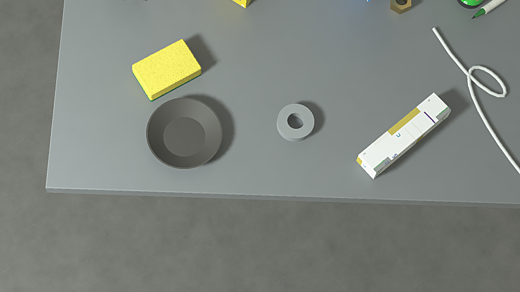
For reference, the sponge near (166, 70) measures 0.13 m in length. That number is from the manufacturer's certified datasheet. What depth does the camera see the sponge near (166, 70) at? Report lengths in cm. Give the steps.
Actual size ≈ 13.0 cm (given)
Endpoints: (140, 84), (193, 55)
Size in pixels = √((193 − 140)² + (84 − 55)²) = 60 px
Focal length ≈ 1130 px
Depth = focal length × actual size / size in pixels = 1130 × 13.0 / 60 = 244.8 cm
